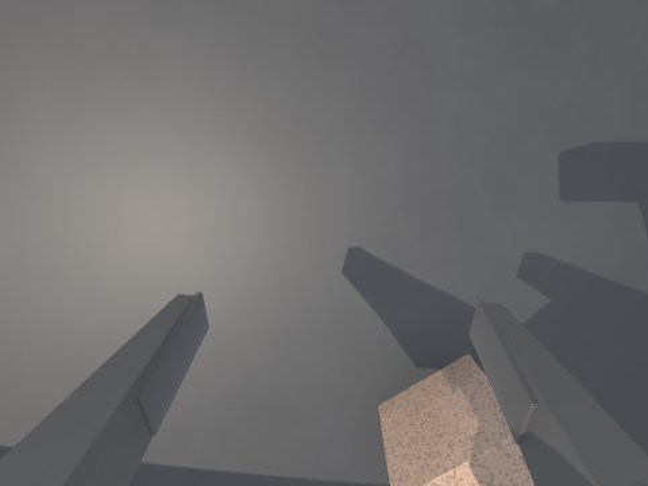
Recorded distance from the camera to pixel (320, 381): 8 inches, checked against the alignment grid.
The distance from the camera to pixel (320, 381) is 8 inches.
